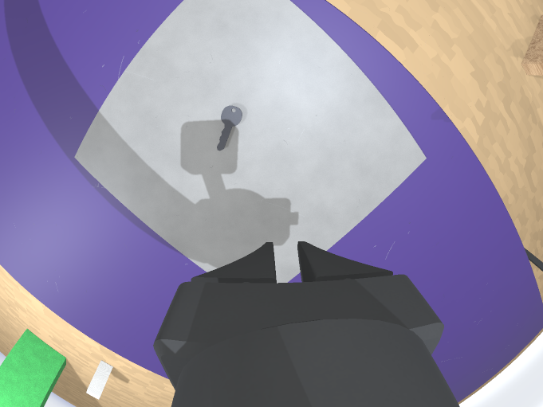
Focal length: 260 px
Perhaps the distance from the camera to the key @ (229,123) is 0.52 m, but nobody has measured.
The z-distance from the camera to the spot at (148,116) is 0.221 m.
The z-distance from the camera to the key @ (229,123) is 0.223 m.
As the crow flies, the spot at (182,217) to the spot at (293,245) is 0.124 m.
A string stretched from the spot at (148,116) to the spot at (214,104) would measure 0.068 m.
